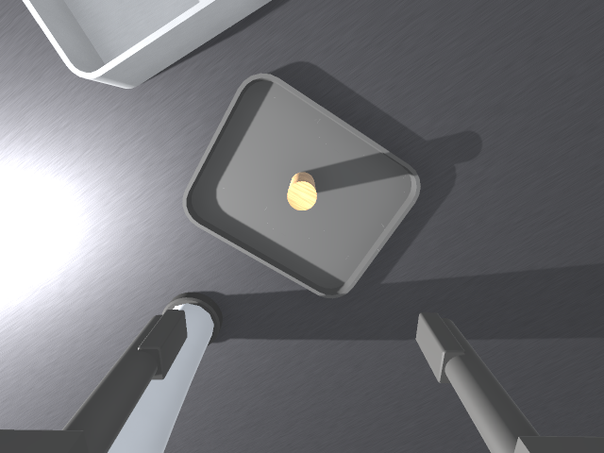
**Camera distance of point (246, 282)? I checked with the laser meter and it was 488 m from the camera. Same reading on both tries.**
488 m can't be right. It looks like about 488 millimeters.

